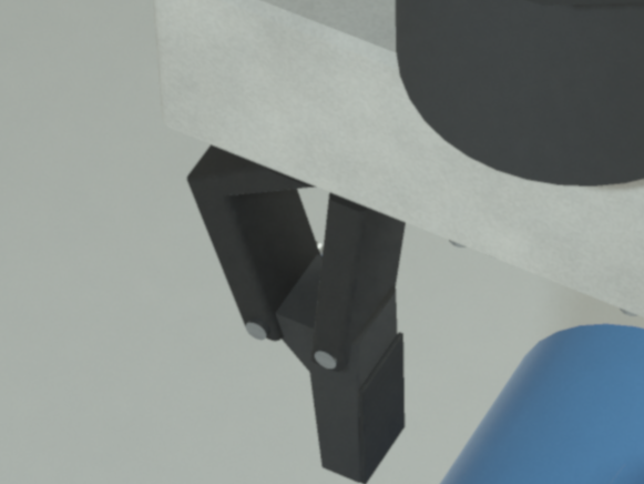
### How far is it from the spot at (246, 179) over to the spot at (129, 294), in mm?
315 mm

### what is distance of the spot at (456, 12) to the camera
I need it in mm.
753 mm

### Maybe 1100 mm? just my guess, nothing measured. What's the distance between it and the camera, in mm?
753 mm

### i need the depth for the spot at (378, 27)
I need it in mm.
801 mm

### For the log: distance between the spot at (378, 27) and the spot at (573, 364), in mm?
152 mm

